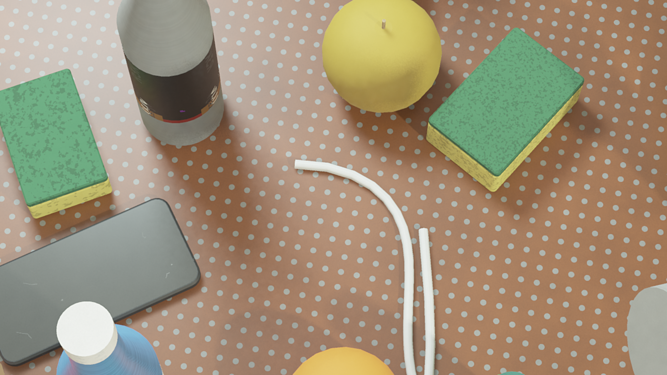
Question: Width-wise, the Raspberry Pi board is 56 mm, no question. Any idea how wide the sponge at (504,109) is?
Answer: ~68 mm

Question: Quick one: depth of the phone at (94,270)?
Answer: ~1086 mm

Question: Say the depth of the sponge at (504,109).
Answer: ~1101 mm

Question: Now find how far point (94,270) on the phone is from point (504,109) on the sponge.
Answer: ~303 mm

